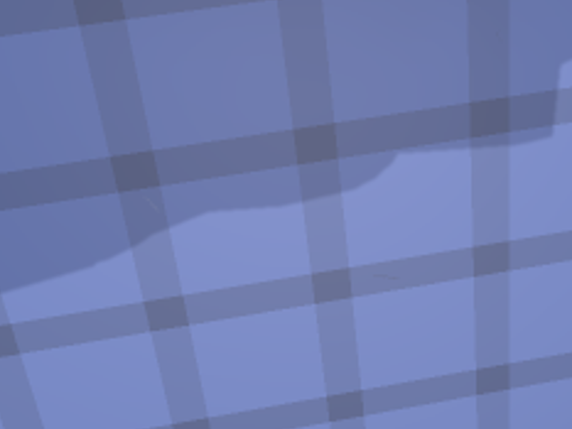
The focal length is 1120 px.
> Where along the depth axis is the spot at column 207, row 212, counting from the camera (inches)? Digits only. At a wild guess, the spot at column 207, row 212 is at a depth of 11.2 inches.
7.7
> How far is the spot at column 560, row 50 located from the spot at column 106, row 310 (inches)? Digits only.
3.6
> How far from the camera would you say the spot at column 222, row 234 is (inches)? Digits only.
7.8
